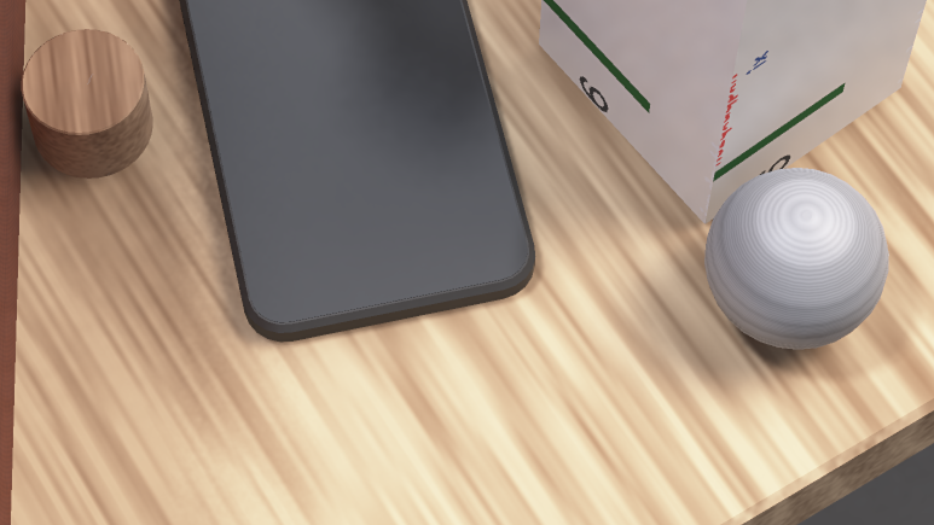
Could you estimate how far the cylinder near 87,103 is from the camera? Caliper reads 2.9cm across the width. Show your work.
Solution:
Physical size ≈ 2.9 cm (your figure)
Edge pixels: (29, 118), (146, 89)
Size in pixels = √((146 - 29)² + (118 - 89)²) = 121 px
Focal length ≈ 2630 px
Distance from the camera = focal length × physical size / size in pixels = 2630 × 2.9 / 121 = 63.0 cm
